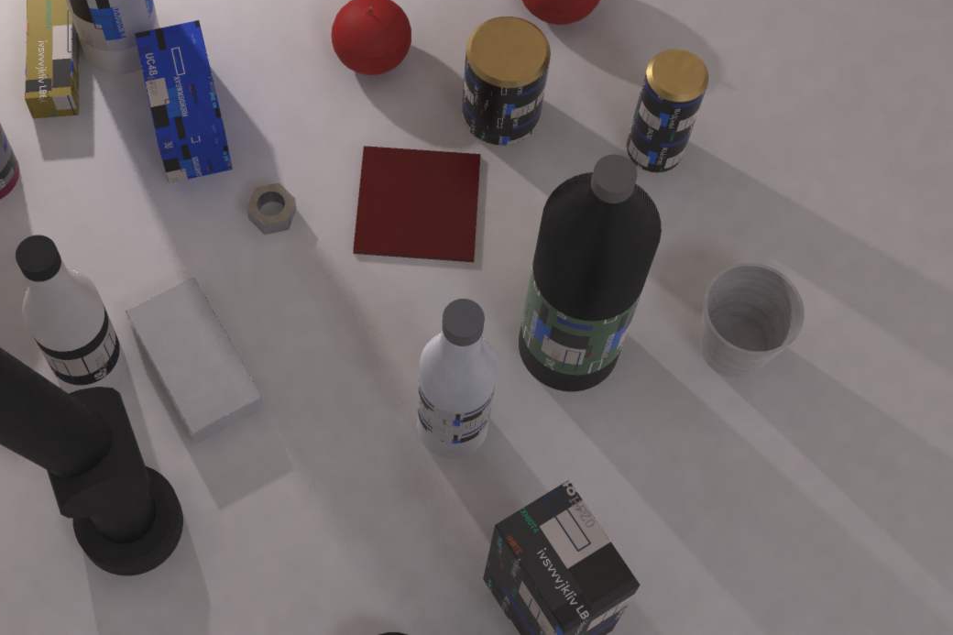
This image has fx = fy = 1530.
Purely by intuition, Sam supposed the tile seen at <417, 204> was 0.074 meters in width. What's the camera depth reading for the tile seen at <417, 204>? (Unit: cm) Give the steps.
Actual span ≈ 10.8 cm
Edge pixels: (358, 199), (477, 208)
Span in the image = sqrt((477 - 358)^2 + (208 - 199)^2) = 119 px
Distance from the camera = focal length * actual span / span in the image = 1530 * 10.8 / 119 = 138.9 cm
